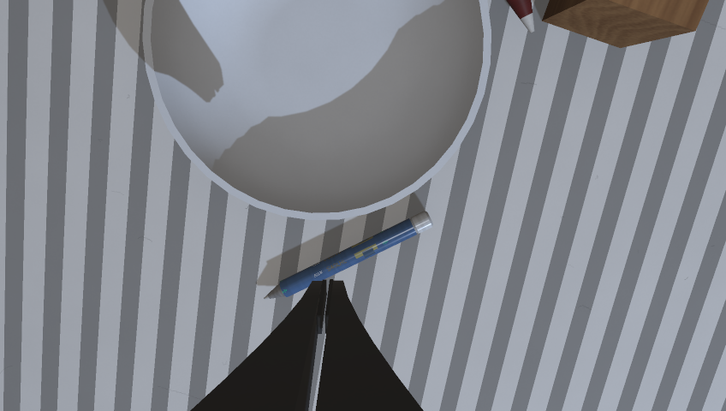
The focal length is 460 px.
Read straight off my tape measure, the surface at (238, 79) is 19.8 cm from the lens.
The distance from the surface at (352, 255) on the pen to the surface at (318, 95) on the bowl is 7.4 cm.
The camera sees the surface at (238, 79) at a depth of 19.8 cm.
